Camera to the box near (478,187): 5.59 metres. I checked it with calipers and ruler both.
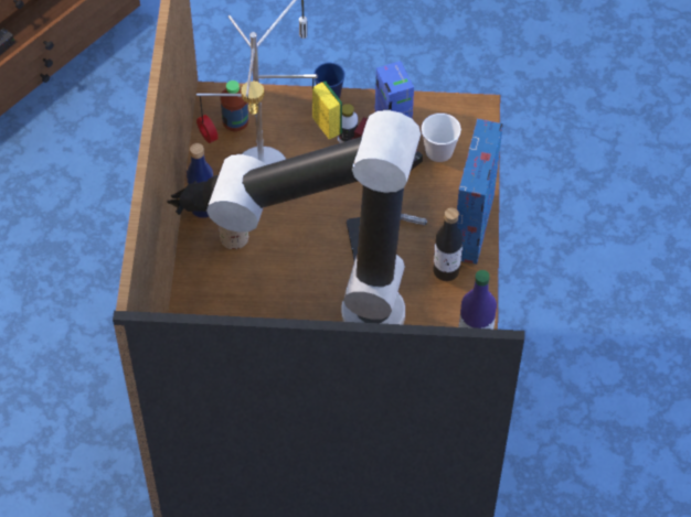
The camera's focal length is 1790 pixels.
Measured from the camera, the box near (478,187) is 5.59 metres away.
